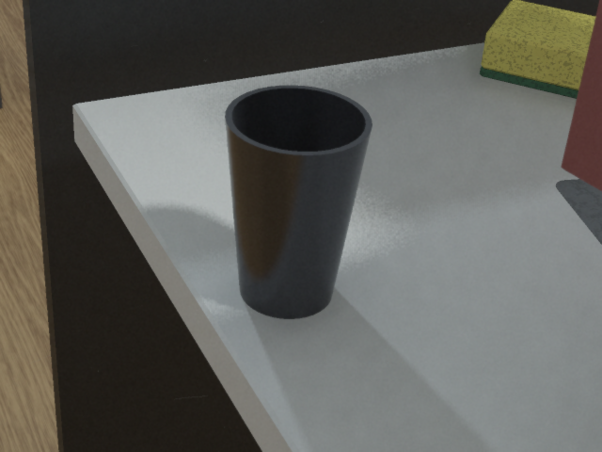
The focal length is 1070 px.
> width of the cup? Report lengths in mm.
about 56 millimeters
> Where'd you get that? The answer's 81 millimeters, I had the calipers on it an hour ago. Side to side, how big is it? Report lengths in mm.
81 millimeters
